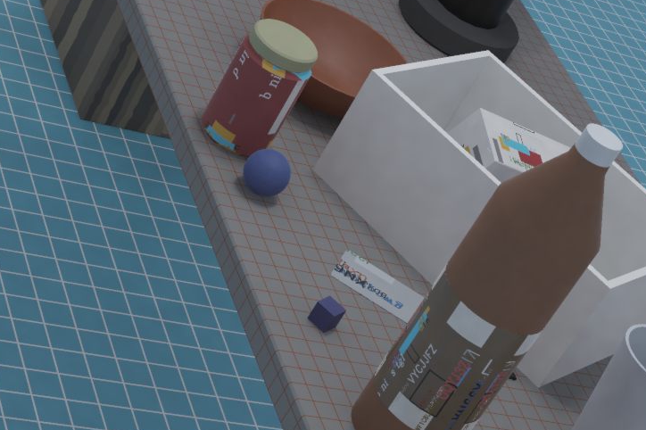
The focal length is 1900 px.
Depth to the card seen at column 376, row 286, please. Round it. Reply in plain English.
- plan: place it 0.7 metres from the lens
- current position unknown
Measured from the camera, the card seen at column 376, row 286 is 1.7 metres away.
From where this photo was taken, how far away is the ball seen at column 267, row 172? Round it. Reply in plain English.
The camera is separated from the ball seen at column 267, row 172 by 1.7 metres.
